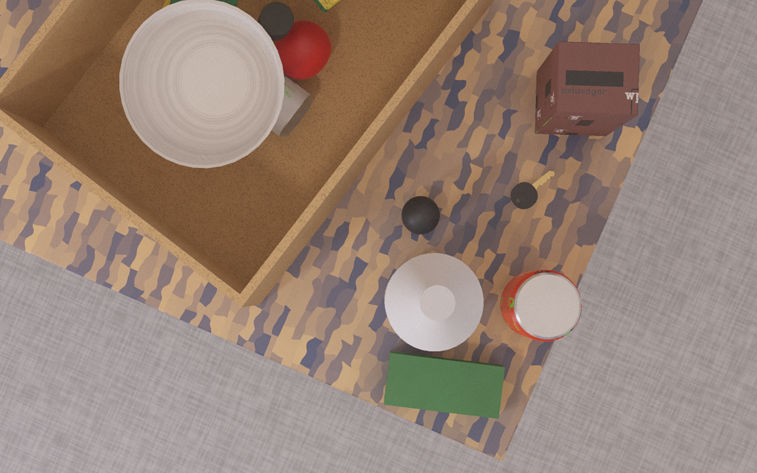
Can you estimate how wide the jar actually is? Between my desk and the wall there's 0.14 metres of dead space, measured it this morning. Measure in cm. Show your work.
Depth ≈ 151.1 cm
Opposite edges: (541, 270), (541, 340)
Apparent span = 340 - 270 = 70 px
Focal length ≈ 1600 px
Real span = depth * apparent span / focal length = 151.1 * 70 / 1600 = 6.6 cm
